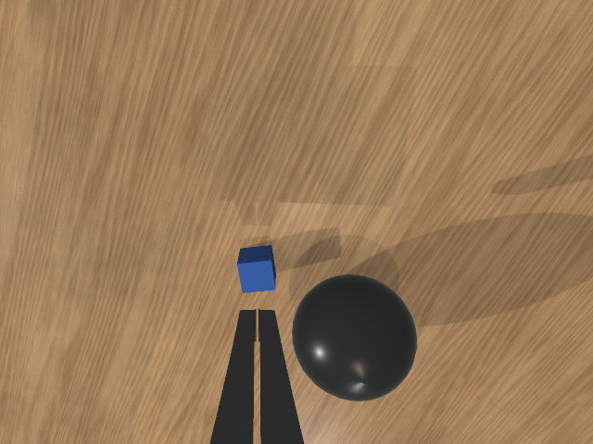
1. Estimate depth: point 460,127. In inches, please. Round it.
around 8 inches
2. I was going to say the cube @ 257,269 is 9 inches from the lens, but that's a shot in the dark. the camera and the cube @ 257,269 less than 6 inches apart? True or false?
false
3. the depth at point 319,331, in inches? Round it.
around 8 inches
